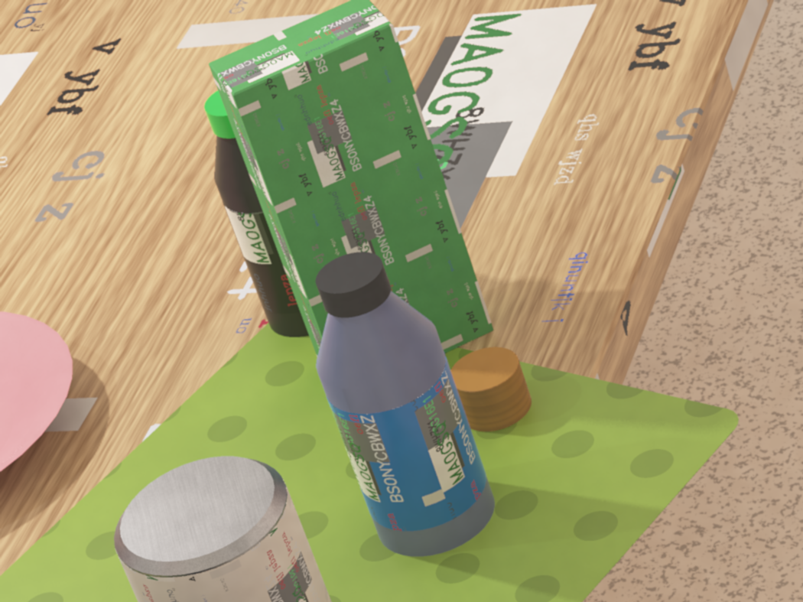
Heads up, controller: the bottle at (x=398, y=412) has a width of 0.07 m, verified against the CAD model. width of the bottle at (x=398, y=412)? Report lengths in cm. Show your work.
Physical size: about 7.0 cm, as given
No estimate is needed, so the answer is 7.0 cm.
